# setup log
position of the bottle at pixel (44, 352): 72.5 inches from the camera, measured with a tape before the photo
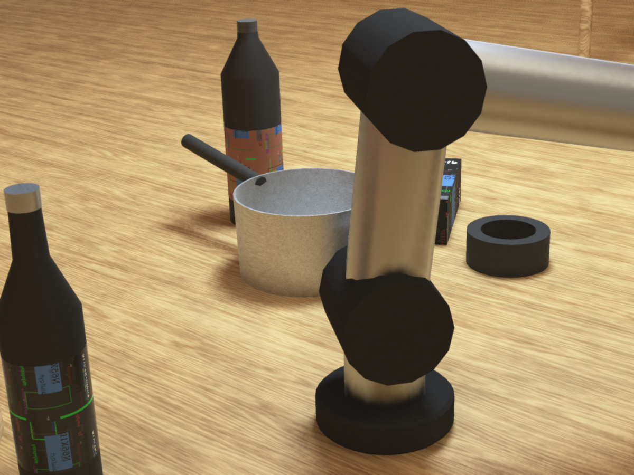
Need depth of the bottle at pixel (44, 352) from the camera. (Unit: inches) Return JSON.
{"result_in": 72.5}

